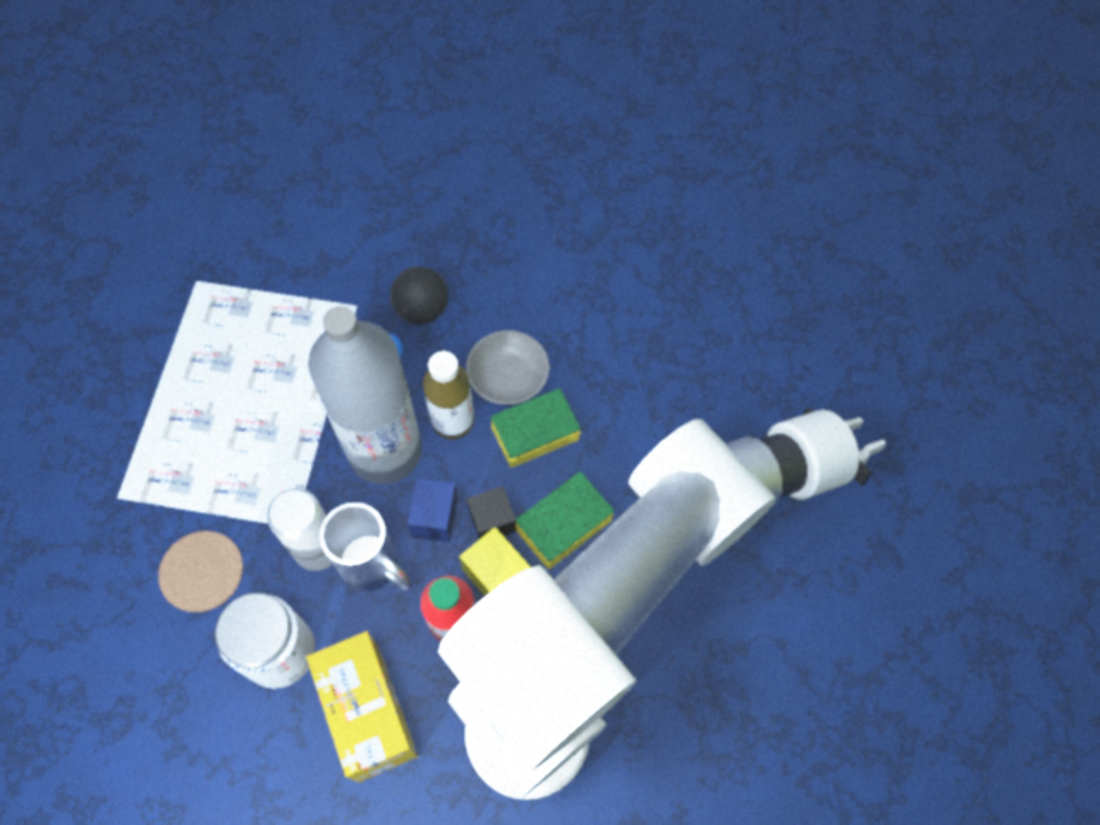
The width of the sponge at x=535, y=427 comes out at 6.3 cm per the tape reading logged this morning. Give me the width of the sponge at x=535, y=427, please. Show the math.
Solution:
Real span ≈ 6.3 cm (from the question)
No estimate is needed, so the answer is 6.3 cm.
